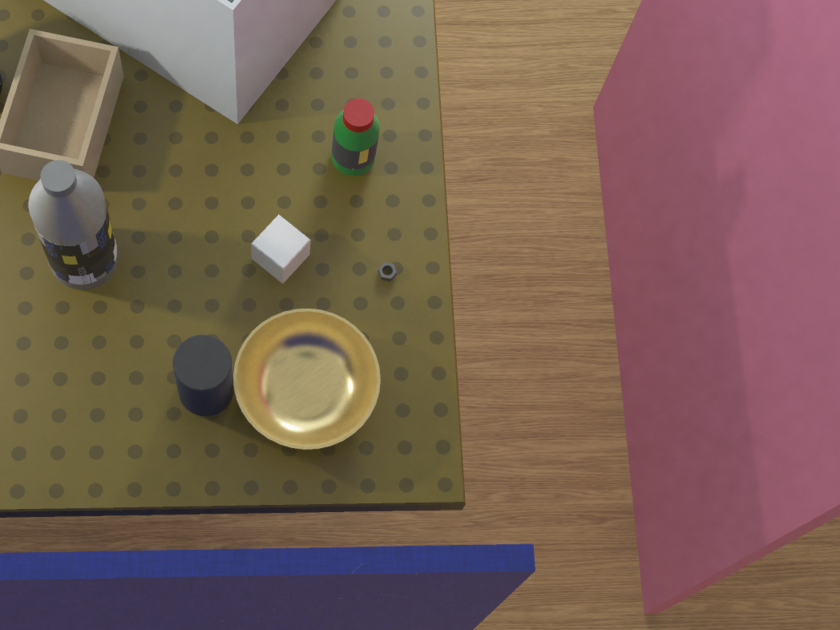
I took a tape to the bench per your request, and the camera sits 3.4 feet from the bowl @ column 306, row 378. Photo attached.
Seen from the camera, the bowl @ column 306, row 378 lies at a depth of 3.4 feet.
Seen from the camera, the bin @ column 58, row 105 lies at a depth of 3.6 feet.
